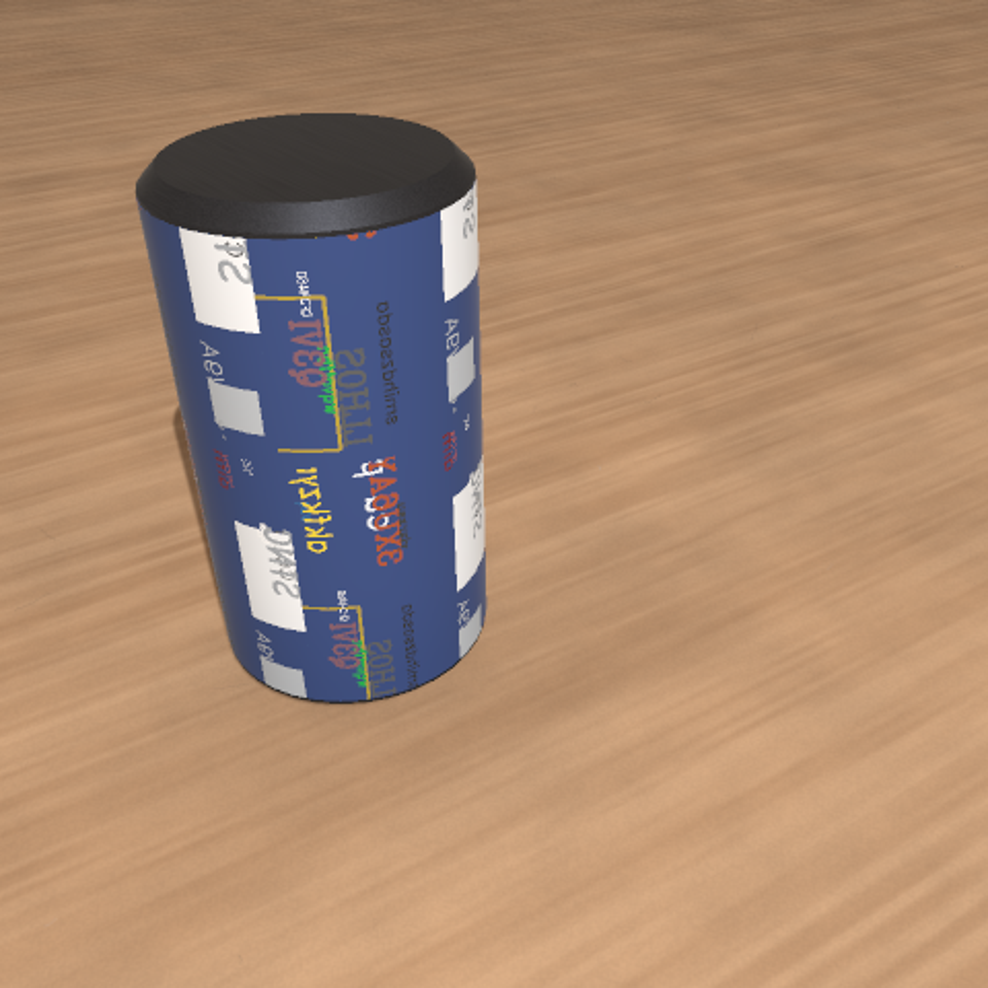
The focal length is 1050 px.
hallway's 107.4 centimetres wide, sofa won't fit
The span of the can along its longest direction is 13 centimetres.
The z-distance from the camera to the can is 19.9 centimetres.
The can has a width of 6.2 centimetres.
